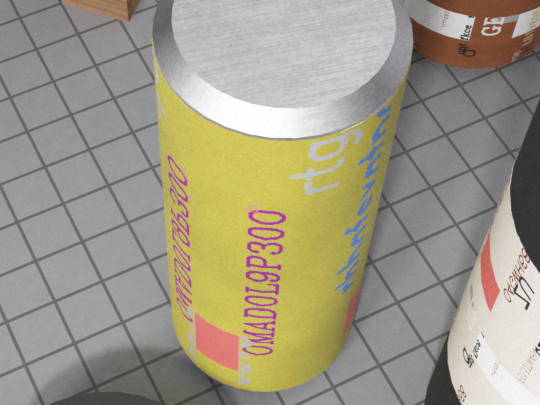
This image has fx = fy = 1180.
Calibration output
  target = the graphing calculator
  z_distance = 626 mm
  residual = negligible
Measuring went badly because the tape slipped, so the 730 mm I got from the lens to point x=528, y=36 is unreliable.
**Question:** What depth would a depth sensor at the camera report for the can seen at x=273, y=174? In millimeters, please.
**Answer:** 236

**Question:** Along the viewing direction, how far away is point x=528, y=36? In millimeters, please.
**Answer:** 388

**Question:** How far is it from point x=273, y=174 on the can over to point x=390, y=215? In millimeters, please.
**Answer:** 139

